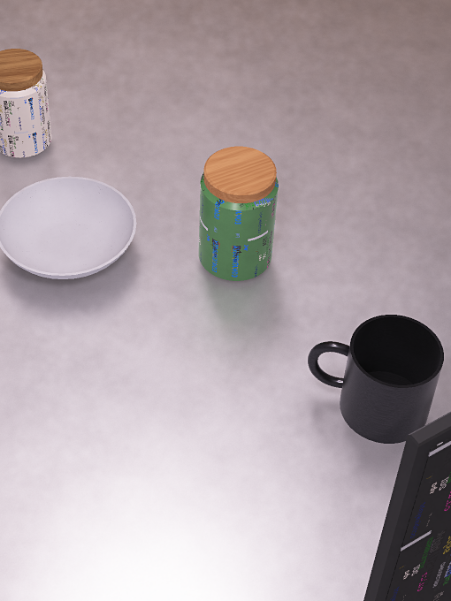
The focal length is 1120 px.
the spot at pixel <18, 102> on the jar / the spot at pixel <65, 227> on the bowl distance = 151 mm
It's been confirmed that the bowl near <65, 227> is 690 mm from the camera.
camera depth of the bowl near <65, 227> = 690 mm
